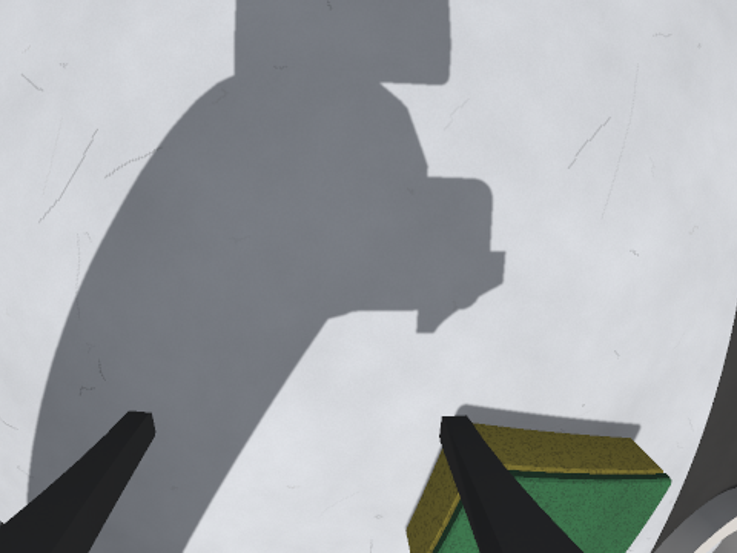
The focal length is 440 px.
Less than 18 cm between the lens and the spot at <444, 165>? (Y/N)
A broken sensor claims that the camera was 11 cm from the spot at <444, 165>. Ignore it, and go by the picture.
Y.
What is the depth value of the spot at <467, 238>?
15 cm.
